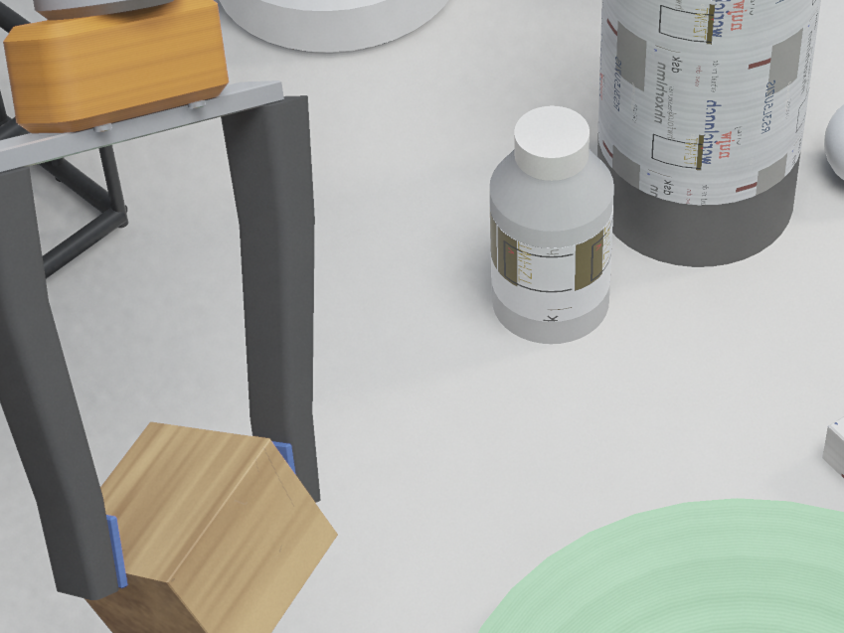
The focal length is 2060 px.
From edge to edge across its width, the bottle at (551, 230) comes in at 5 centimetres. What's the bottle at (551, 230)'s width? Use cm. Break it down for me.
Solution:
Physical size = 5.0 cm, as given
No estimate is needed, so the answer is 5.0 cm.
